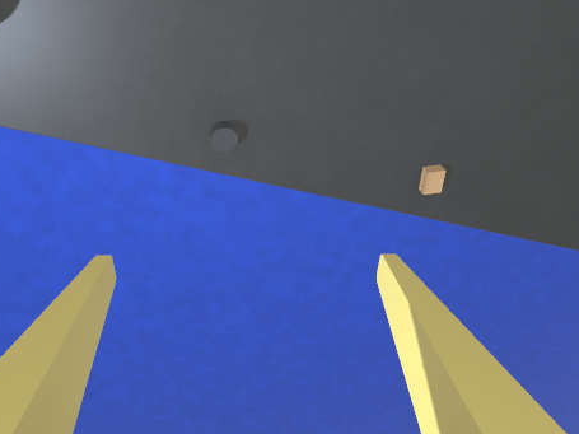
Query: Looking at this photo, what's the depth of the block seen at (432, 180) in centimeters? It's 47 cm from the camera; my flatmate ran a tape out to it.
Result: 47 cm, as you mentioned.
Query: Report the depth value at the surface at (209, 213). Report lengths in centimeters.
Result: It's 125.7 cm away.
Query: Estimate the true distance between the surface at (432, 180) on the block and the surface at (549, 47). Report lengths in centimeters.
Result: It comes to 15.5 cm.
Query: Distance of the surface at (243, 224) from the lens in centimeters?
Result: 130.9 cm.
